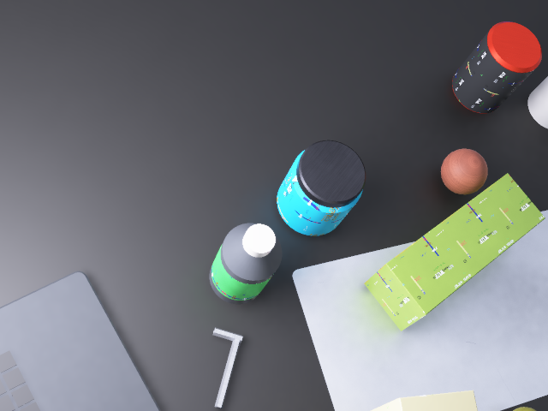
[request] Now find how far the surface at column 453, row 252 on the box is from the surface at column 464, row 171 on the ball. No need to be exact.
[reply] 0.12 m
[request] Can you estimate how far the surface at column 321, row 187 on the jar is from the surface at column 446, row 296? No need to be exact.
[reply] 0.18 m
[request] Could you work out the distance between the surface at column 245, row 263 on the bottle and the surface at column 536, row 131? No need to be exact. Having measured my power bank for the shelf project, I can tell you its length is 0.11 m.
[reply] 0.5 m
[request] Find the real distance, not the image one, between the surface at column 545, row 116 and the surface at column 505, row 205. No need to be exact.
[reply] 0.2 m
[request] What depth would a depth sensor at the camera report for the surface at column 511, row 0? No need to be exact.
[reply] 1.13 m
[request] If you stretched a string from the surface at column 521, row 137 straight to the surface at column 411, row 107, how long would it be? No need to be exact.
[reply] 0.16 m
